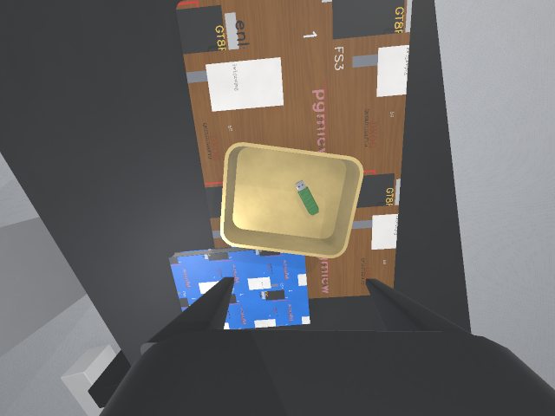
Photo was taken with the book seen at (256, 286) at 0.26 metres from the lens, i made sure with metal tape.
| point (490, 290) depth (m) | 1.089 |
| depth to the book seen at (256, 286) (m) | 0.26 |
